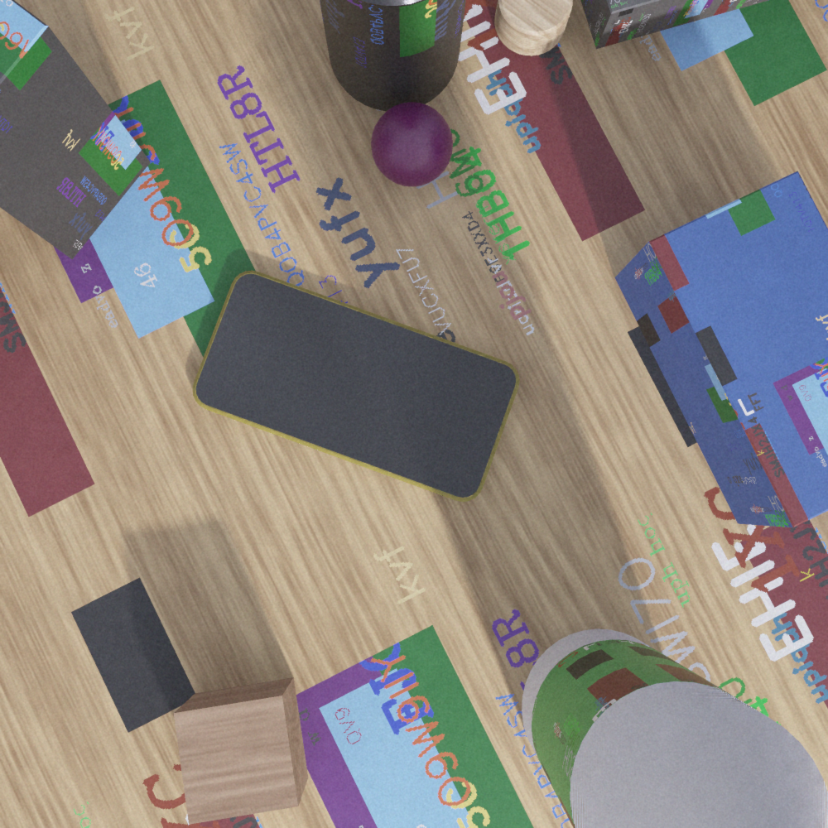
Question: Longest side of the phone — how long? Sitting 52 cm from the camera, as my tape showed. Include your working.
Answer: Depth ~ 52.0 cm (given)
Opposite edges: (213, 333), (499, 437)
Span in pixels = sqrt((499 - 213)**2 + (437 - 333)**2) = 304 px
Focal length ~ 1060 px
True span = depth * span in pixels / focal length = 52.0 * 304 / 1060 = 14.9 cm
